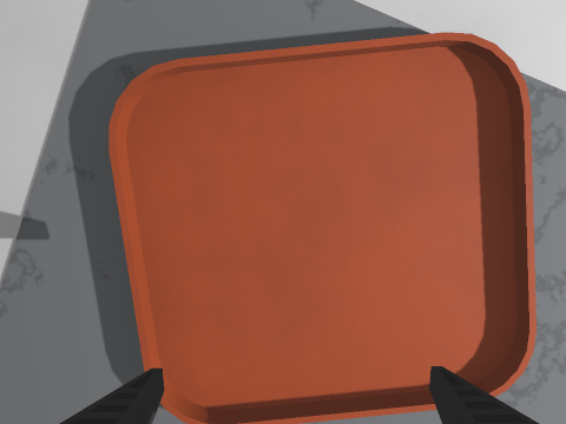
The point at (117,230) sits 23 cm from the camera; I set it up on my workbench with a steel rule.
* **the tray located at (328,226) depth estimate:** 22.3 cm.
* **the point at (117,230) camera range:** 23 cm.
